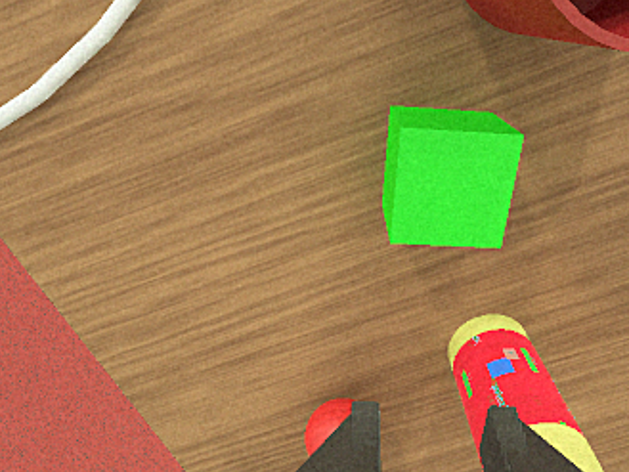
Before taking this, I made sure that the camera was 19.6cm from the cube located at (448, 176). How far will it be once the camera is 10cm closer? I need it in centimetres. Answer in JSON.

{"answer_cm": 9.6}

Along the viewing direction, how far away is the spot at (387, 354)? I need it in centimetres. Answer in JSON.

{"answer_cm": 28.7}

